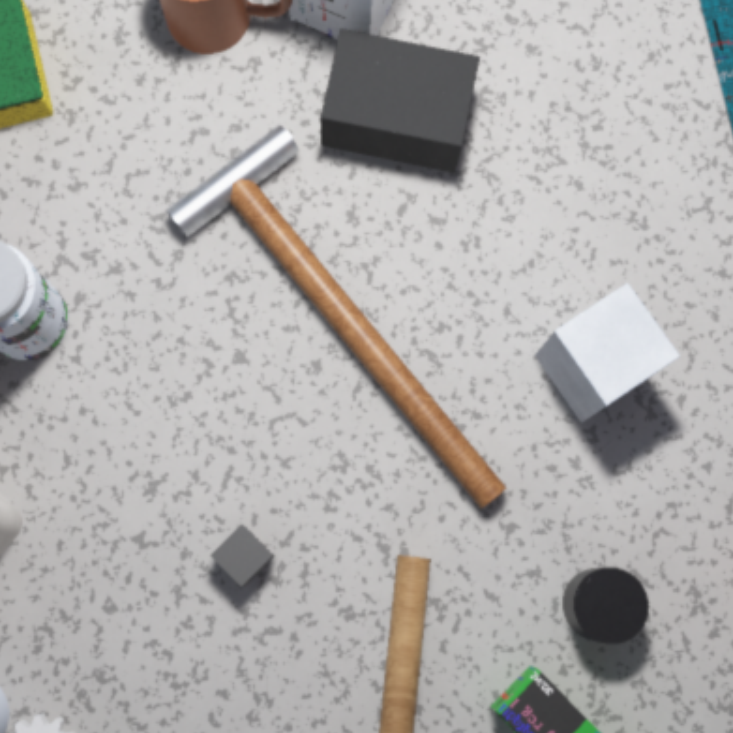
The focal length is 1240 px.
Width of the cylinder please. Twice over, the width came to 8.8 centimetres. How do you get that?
Physical size ≈ 8.8 cm (from the question)
No estimate is needed, so the answer is 8.8 cm.
